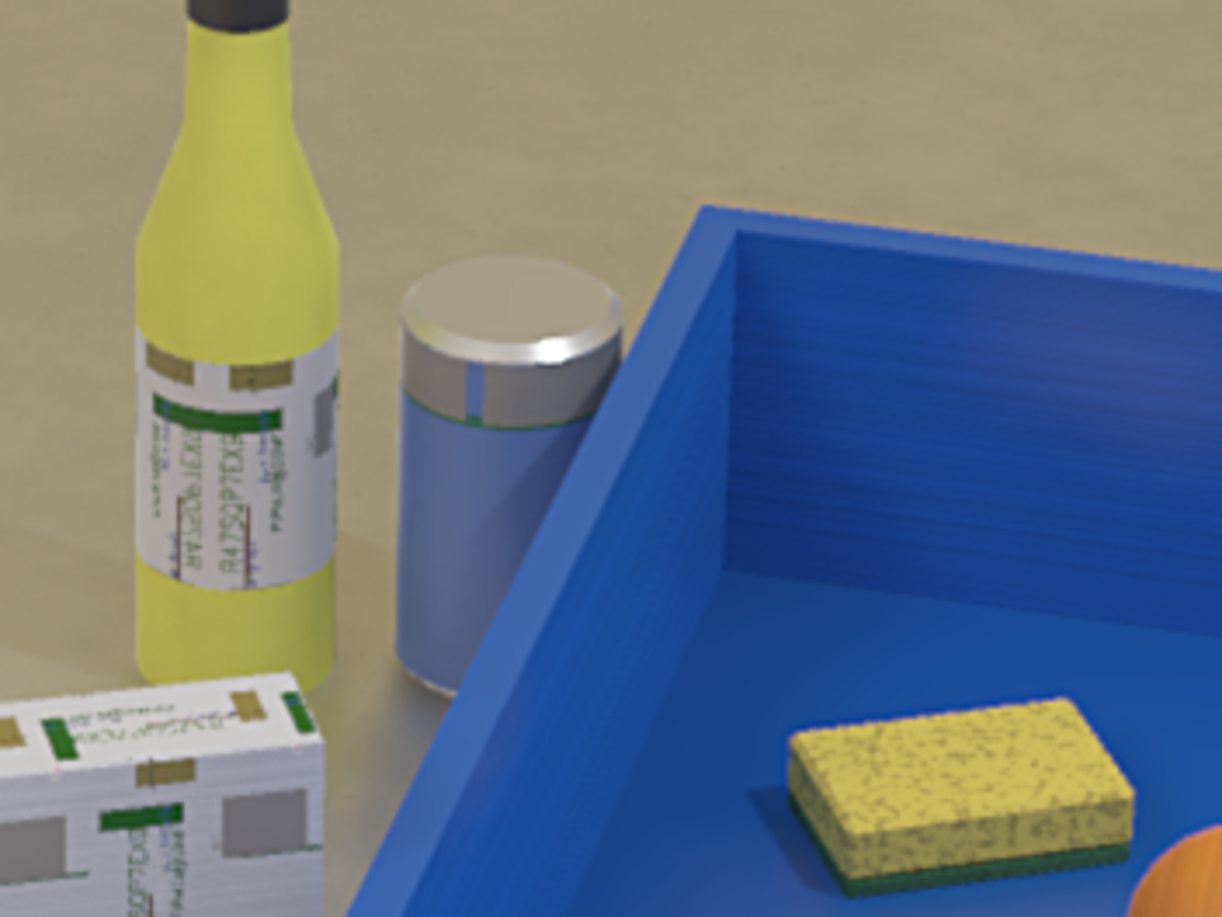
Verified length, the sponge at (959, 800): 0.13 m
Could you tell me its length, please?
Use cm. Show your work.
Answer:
Real size ≈ 13.0 cm (from the question)
There's nothing to calculate: the length is 13.0 cm.
